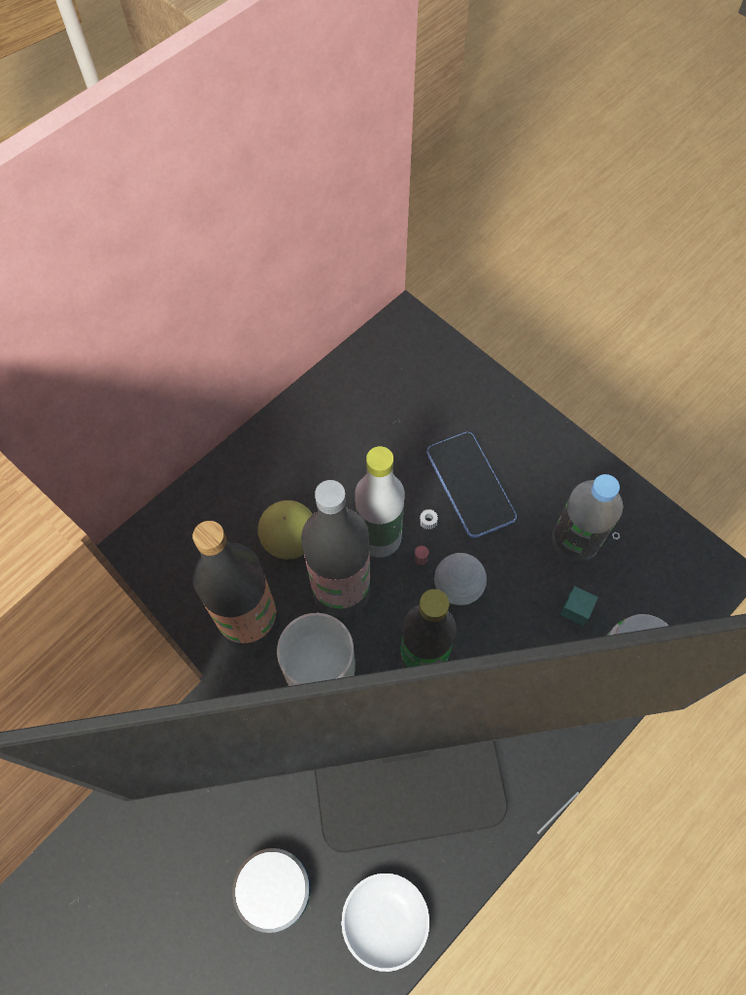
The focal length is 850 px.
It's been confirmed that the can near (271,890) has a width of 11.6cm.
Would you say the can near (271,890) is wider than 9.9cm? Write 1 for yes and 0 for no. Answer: 1
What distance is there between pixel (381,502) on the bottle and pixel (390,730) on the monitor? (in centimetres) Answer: 43.4
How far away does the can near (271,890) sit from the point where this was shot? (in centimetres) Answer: 127.8
